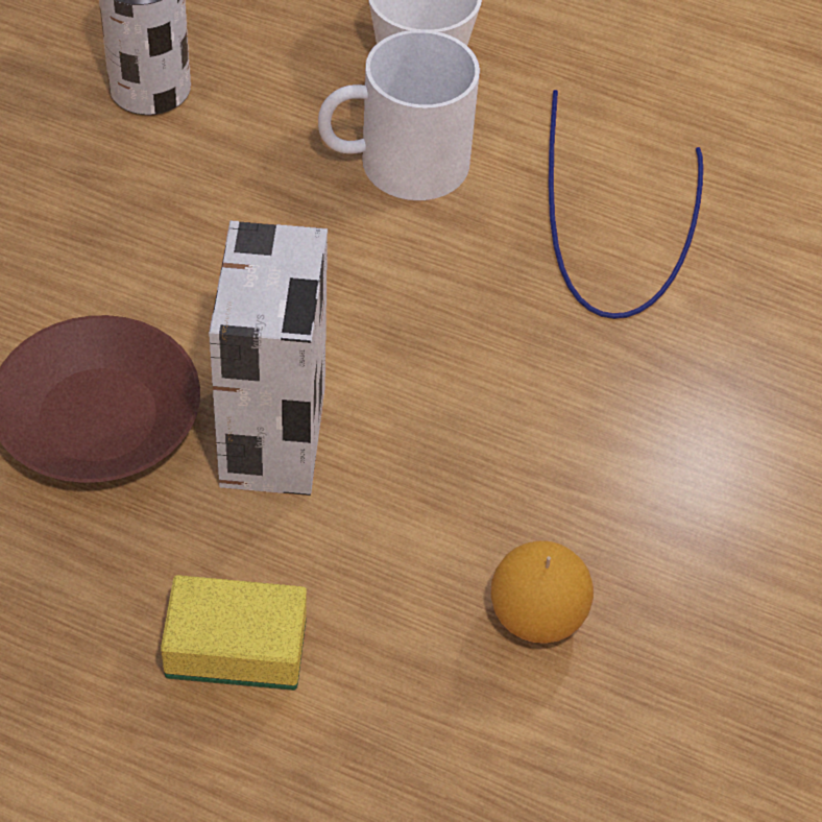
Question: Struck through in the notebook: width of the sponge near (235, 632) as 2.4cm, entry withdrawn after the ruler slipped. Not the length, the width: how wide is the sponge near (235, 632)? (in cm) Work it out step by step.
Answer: Distance from the camera ≈ 111.4 cm
Edges: (165, 626), (303, 639)
Apparent span = sqrt((303 - 165)^2 + (639 - 626)^2) = 139 px
Focal length ≈ 1780 px
Actual span = distance from the camera * apparent span / focal length = 111.4 * 139 / 1780 = 8.7 cm
